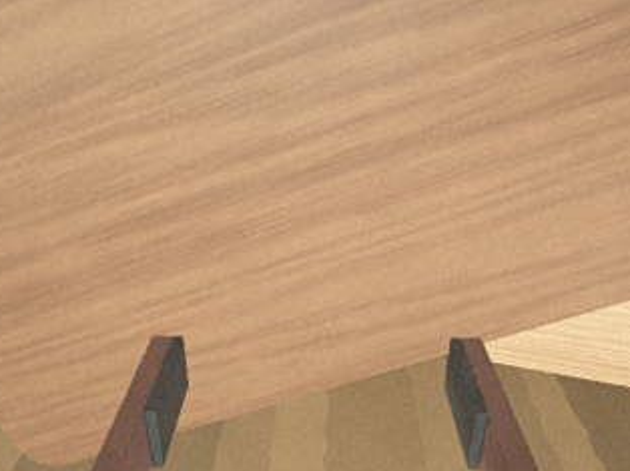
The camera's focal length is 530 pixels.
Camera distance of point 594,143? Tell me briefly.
Approximately 177 mm.

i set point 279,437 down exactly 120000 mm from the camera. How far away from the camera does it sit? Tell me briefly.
About 598 mm, going by the photo. Is 120000 mm a typo?

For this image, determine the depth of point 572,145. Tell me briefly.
The depth is 178 mm.

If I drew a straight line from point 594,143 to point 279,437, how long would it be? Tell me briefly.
My estimate is 506 mm.

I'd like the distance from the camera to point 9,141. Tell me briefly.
I'd say 180 mm.

